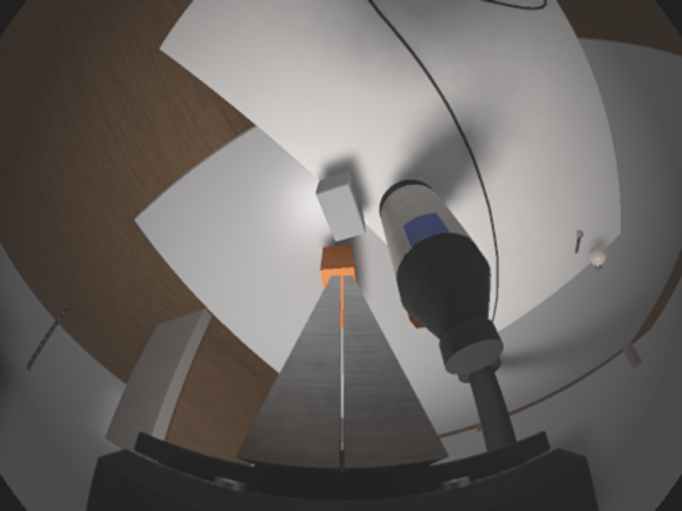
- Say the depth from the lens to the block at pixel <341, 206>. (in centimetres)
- 19 cm
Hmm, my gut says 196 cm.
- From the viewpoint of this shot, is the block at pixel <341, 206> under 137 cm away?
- Yes
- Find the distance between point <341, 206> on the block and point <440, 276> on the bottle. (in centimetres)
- 10 cm
